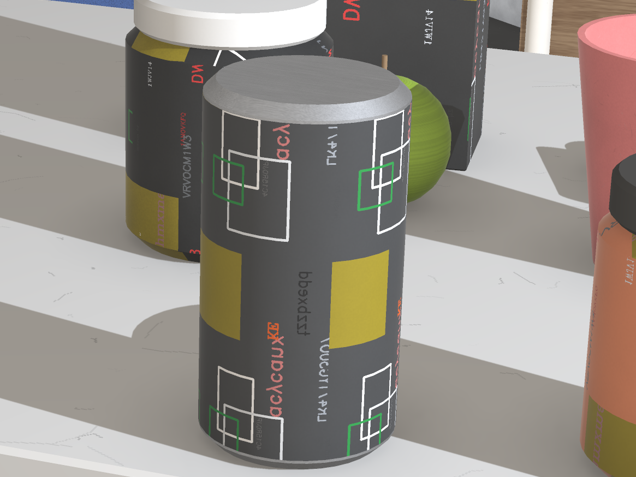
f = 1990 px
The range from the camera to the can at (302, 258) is 0.611 meters.
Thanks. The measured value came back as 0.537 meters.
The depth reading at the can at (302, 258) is 0.537 meters.
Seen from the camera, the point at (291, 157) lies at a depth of 0.528 meters.
